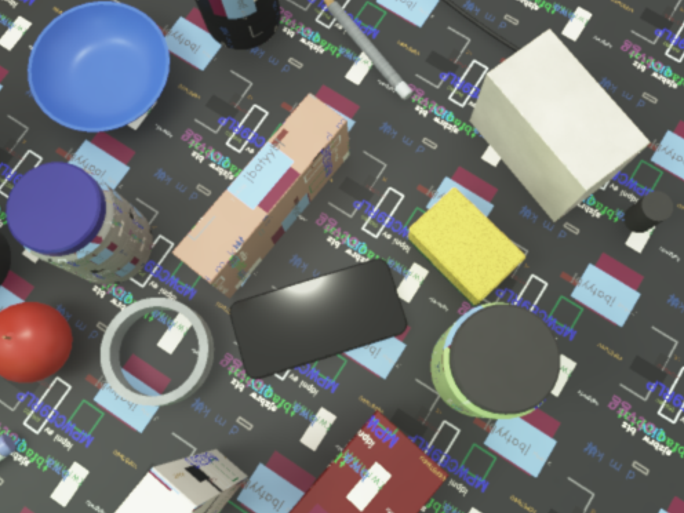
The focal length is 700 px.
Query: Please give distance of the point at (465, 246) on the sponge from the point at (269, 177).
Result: 6.9 inches
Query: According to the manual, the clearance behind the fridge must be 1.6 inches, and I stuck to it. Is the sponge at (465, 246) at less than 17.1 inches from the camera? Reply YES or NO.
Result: NO
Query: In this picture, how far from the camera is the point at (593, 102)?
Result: 21.8 inches
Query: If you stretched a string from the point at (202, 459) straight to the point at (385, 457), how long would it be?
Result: 5.4 inches
